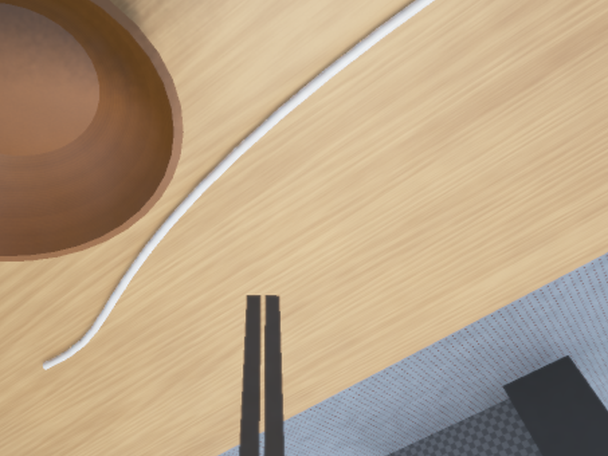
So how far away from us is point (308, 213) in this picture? It's about 25.5 cm away.
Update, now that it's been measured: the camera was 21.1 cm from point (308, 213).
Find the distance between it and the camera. From what you told me, 21.1 cm.
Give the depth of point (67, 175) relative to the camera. That's 15.6 cm.
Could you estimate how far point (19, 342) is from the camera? It's 22.1 cm away.
